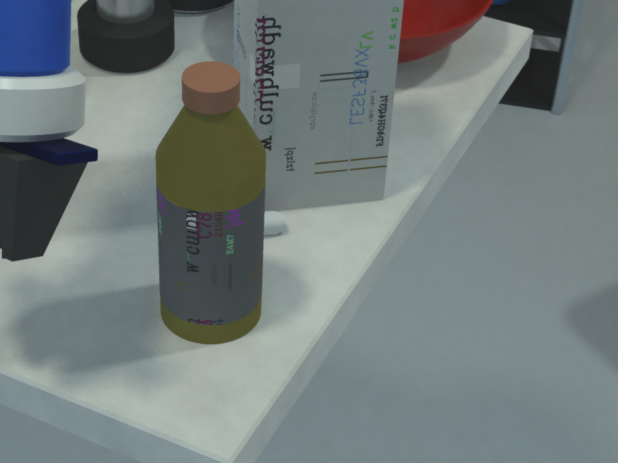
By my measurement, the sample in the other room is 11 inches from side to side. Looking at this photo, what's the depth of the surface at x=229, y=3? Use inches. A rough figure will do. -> 42
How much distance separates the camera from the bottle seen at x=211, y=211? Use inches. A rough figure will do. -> 28
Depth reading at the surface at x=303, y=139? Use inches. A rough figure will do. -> 33
